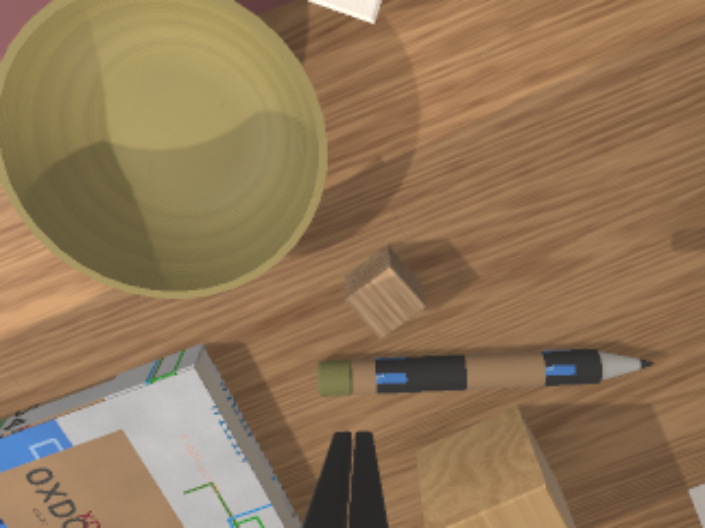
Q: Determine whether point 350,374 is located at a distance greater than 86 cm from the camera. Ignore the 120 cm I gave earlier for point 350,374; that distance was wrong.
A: nope
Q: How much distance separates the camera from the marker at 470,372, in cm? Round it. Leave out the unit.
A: 28
